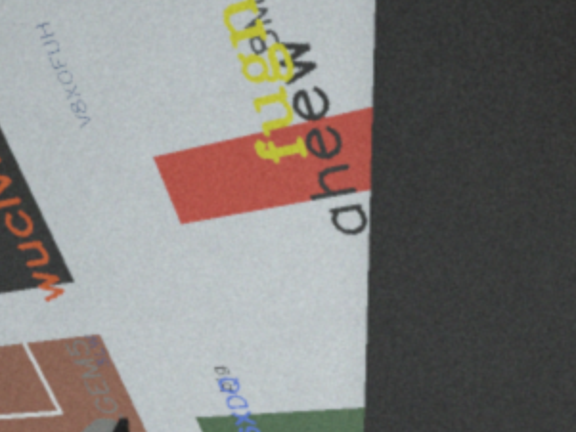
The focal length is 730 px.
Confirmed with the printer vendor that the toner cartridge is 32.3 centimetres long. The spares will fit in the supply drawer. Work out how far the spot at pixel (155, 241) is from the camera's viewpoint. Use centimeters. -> 32.7 cm
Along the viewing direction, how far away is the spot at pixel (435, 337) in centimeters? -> 29.2 cm
